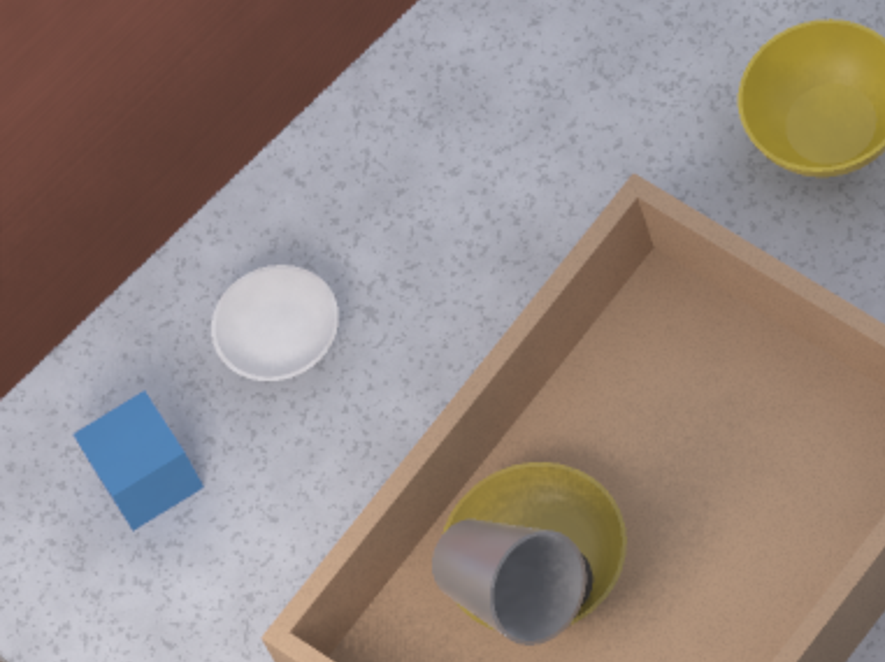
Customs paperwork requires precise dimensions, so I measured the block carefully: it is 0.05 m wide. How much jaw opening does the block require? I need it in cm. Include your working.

Real size = 5.0 cm (as stated)
Answer: 5.0 cm
